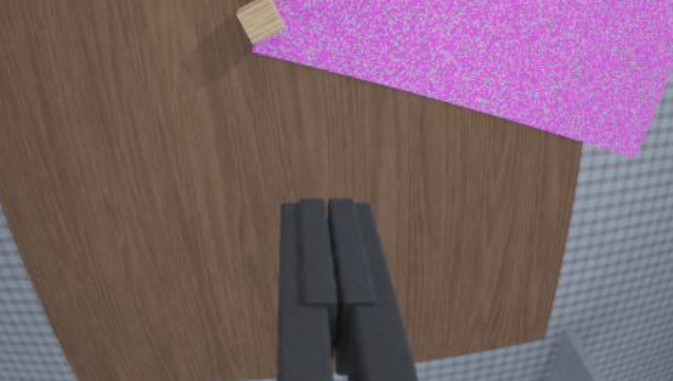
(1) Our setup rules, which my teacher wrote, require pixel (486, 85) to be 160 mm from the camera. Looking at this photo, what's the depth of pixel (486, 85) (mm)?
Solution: 454 mm.
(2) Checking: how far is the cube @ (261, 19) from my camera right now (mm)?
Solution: 381 mm.
